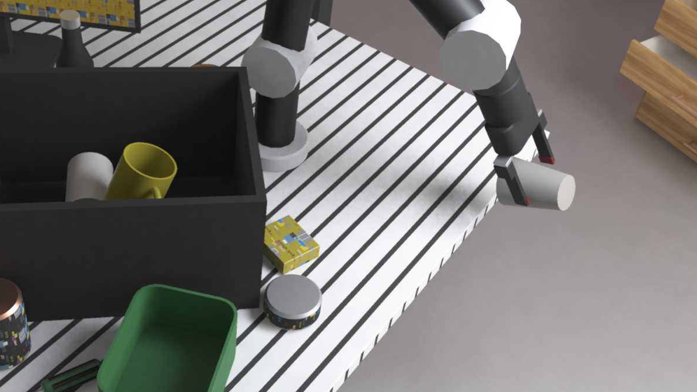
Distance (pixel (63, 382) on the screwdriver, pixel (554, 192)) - 30.5 inches
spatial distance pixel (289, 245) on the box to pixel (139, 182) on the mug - 10.4 inches
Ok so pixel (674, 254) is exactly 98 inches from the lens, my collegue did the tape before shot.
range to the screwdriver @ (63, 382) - 48 inches
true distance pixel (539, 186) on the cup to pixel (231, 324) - 21.9 inches
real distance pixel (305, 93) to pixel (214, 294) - 22.5 inches
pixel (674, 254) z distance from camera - 98 inches
